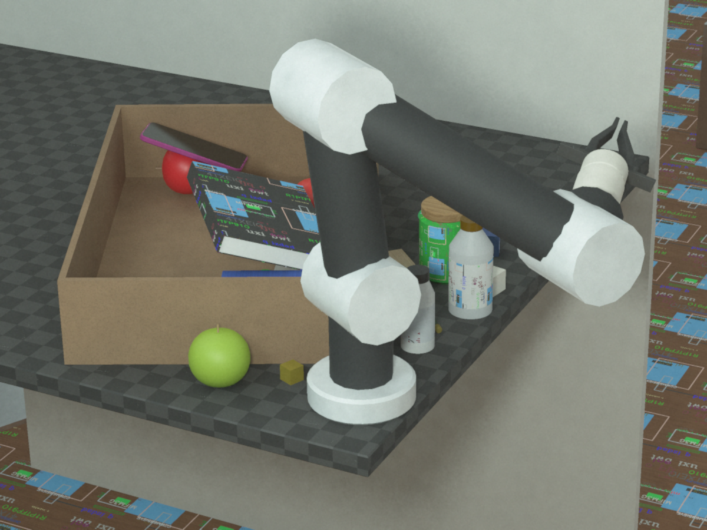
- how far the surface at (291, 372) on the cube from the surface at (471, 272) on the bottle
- 0.29 m
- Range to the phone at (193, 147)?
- 2.97 m from the camera.
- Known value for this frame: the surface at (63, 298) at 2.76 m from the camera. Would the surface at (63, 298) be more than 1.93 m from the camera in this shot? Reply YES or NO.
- YES
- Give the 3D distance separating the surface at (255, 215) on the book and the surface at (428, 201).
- Straight line: 0.28 m.
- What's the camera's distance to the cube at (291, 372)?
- The camera is 2.74 m from the cube at (291, 372).
